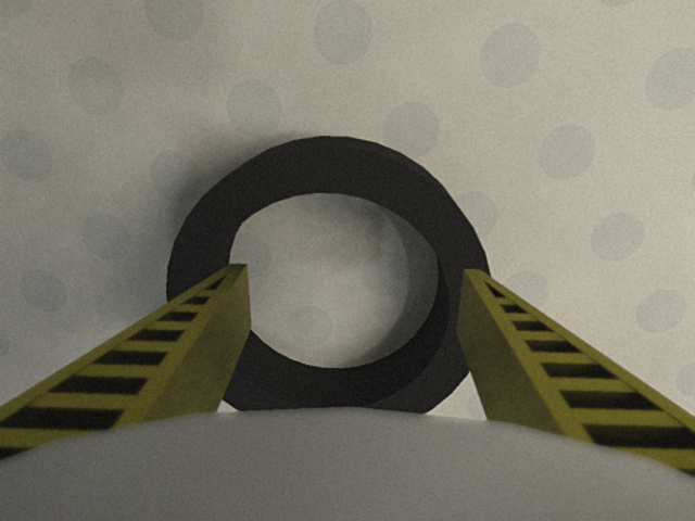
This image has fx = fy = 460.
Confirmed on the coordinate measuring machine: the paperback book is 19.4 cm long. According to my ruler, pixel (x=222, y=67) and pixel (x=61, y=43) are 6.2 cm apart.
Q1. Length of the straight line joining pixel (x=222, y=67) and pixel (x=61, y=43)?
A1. 6.2 cm

